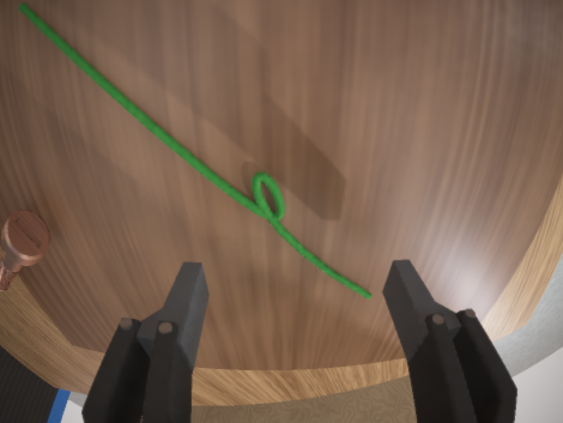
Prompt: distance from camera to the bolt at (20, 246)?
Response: 10.3 cm

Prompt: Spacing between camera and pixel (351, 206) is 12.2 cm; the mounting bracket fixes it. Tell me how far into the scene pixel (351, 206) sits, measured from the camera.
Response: 12.2 cm

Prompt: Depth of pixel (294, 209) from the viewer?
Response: 12.2 cm

